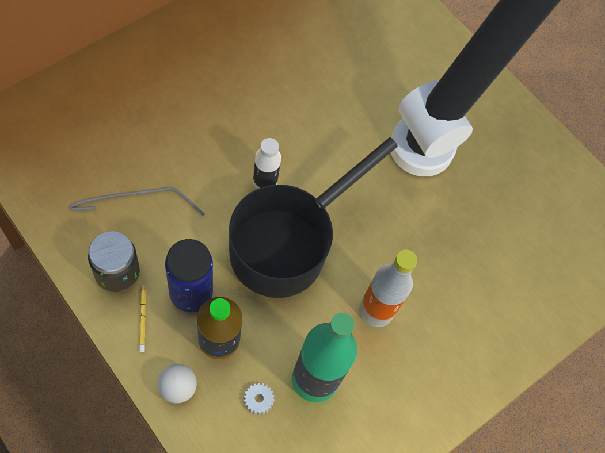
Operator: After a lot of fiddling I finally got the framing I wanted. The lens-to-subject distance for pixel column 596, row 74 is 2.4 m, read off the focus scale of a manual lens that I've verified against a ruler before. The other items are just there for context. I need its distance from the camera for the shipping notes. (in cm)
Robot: 240 centimetres
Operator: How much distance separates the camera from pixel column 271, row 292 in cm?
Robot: Roughly 134.1 centimetres
